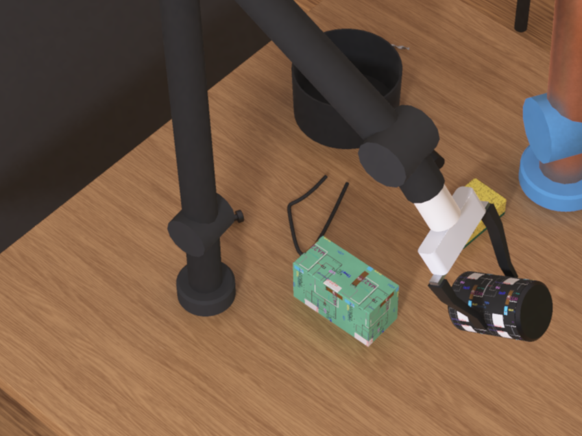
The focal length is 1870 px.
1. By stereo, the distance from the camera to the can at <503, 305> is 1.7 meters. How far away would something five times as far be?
8.5 meters
